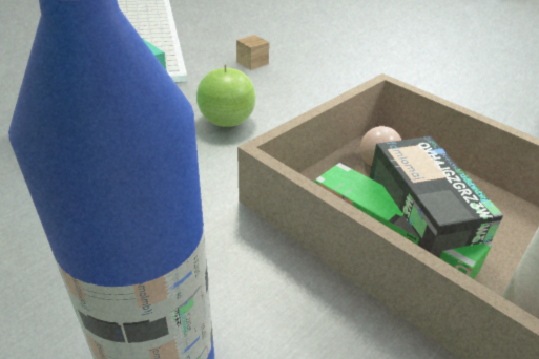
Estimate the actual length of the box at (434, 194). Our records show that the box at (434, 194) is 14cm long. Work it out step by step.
Actual size ~ 14.0 cm (your figure)
Answer: 14.0 cm
